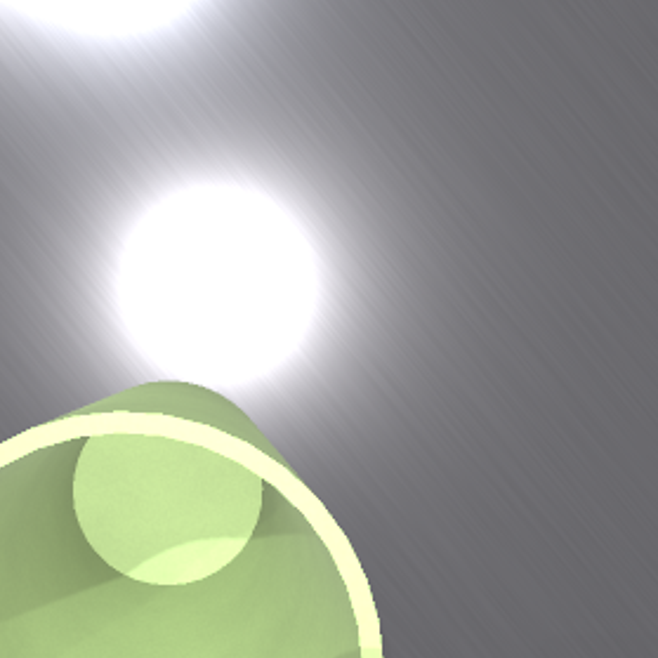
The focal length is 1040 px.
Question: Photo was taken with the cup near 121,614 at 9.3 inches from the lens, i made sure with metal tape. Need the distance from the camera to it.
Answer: 9.3 inches.

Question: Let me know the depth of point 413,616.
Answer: 10.5 inches.

